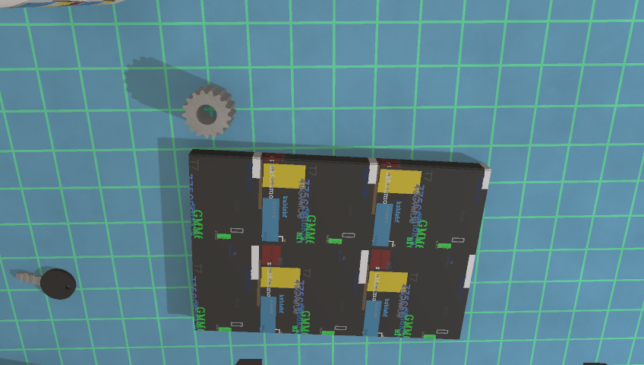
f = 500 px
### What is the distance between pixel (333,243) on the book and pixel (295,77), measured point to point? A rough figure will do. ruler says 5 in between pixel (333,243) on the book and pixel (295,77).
5 in

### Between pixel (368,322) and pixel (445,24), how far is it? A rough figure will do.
9 in

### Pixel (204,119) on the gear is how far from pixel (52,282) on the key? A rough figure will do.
7 in

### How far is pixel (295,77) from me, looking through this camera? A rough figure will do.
14 in

